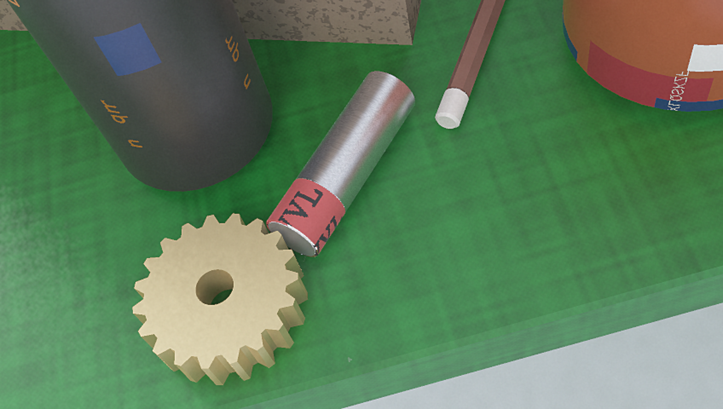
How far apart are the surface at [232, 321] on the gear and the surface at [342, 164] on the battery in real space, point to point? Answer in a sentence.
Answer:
Between the surface at [232, 321] on the gear and the surface at [342, 164] on the battery, the distance is 6.5 centimeters.
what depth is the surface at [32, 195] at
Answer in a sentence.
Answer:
The camera depth at the surface at [32, 195] is 32.8 centimeters.
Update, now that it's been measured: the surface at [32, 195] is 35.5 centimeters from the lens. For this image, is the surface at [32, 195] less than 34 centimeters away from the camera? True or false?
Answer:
false
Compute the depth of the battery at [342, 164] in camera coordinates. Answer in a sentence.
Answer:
The distance from the camera to the battery at [342, 164] is 31.2 centimeters.
